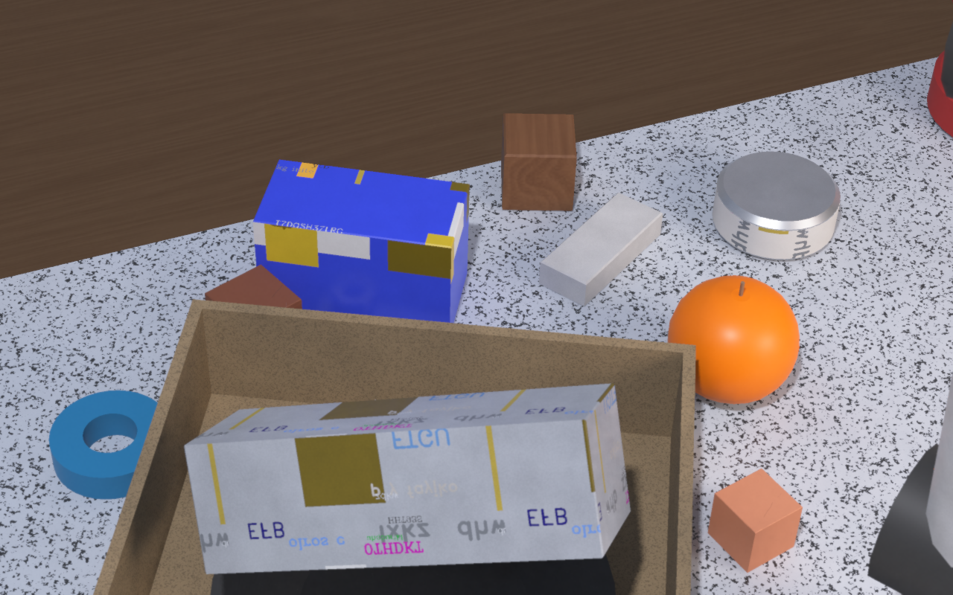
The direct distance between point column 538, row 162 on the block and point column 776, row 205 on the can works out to 16 cm.
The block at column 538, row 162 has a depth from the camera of 121 cm.
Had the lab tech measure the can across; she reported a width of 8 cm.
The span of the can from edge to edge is 8 cm.
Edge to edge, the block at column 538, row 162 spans 5 cm.
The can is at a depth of 115 cm.
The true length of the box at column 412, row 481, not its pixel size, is 21 cm.
